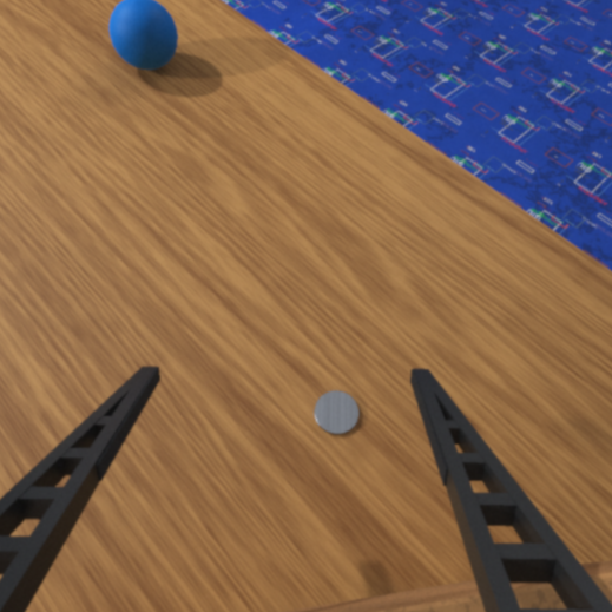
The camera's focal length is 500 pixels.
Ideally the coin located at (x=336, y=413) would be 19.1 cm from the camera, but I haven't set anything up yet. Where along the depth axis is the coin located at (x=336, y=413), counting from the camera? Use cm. ~21.3 cm
